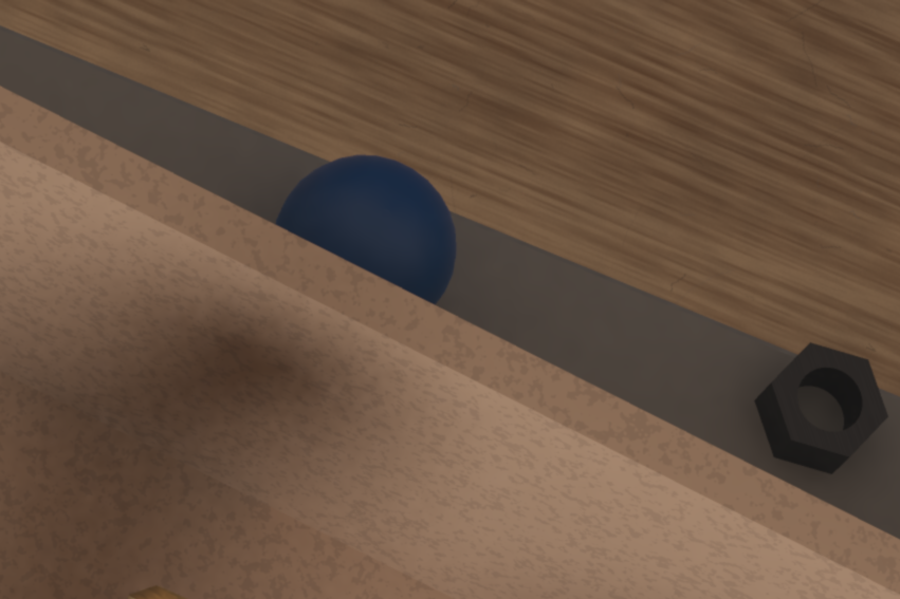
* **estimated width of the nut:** 32 mm
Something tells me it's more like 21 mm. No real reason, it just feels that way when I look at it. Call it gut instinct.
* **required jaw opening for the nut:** 32 mm
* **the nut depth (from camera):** 1093 mm
